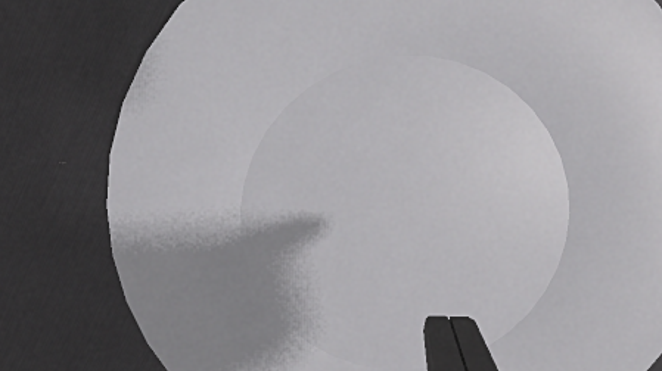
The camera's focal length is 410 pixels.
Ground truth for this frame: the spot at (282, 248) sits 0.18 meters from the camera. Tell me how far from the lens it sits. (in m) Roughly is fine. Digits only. 0.18
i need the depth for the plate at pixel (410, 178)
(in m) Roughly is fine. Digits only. 0.17
